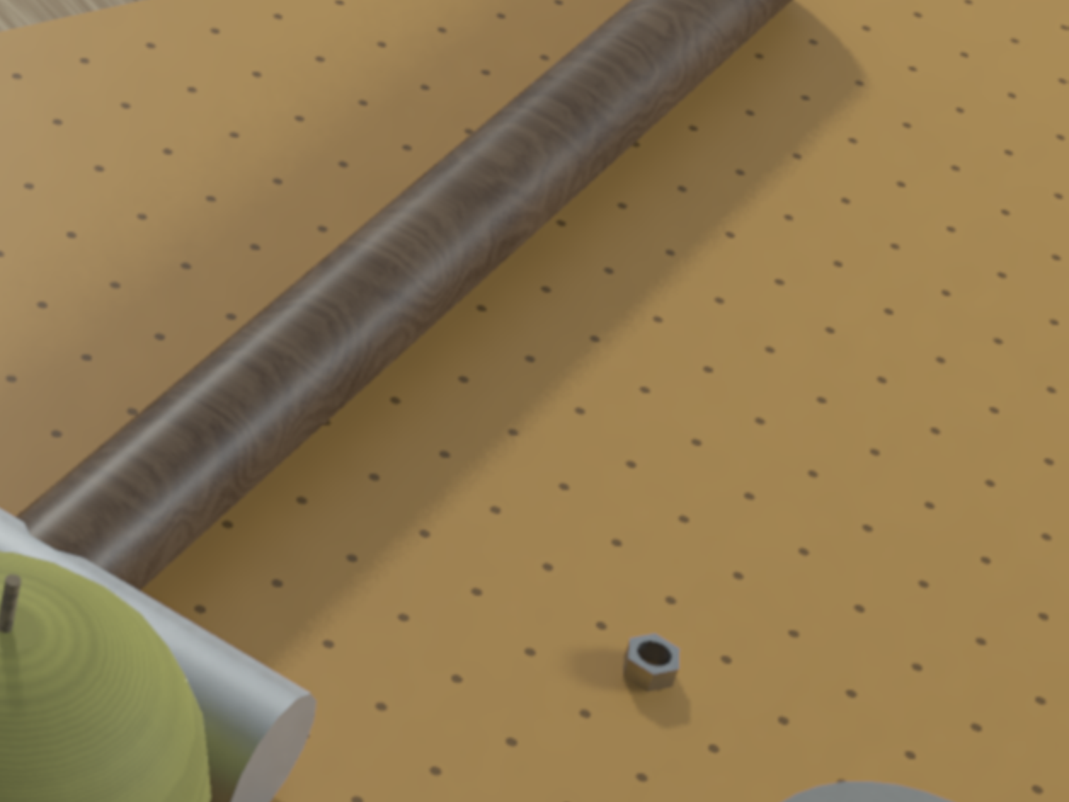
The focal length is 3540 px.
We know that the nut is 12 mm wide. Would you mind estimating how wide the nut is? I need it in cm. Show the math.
True size = 1.2 cm (your figure)
So the width is 1.2 cm.
